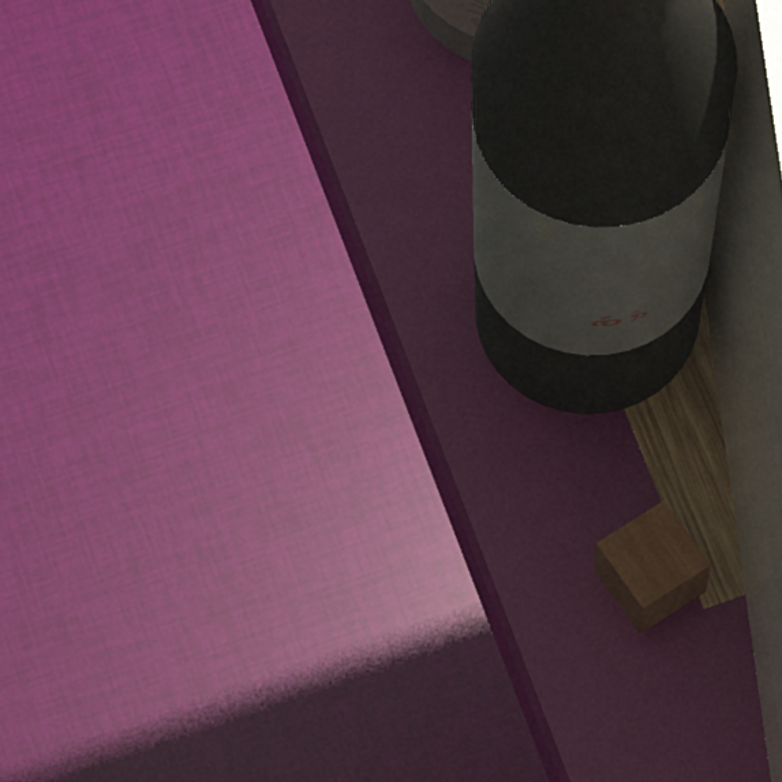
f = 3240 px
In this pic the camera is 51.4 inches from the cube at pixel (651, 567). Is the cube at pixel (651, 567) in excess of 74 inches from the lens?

No

